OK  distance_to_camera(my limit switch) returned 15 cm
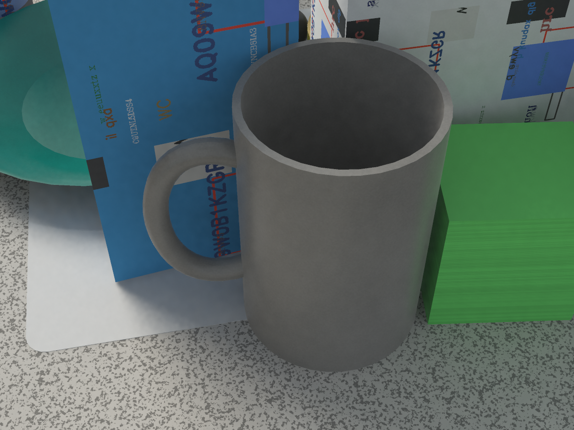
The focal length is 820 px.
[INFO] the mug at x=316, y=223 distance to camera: 27.5 cm
